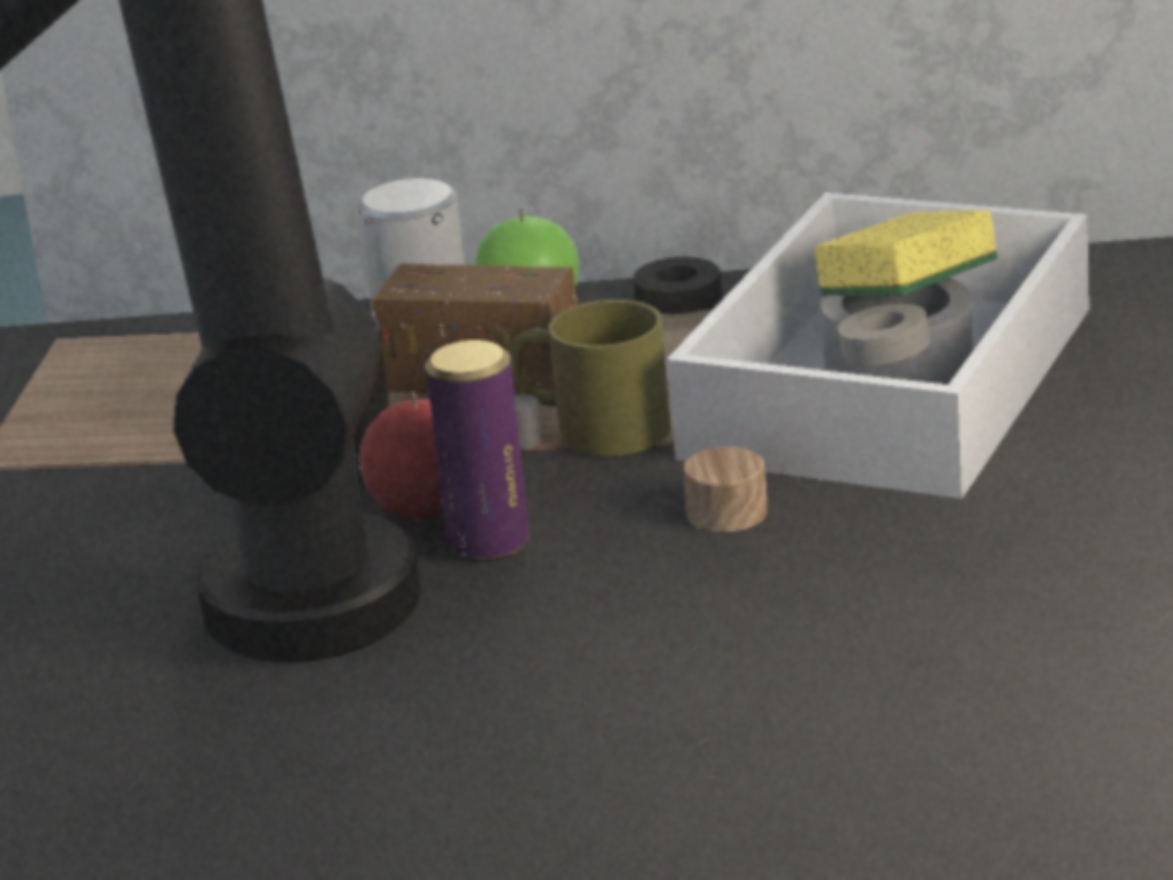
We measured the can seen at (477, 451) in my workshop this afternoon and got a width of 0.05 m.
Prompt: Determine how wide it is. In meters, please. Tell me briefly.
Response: 0.05 m

